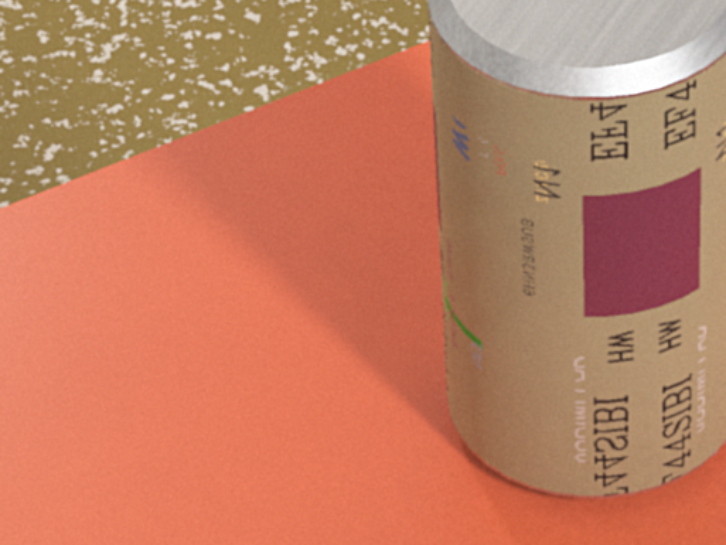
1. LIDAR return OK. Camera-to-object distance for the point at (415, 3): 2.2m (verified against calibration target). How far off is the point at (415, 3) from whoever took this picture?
2.2m
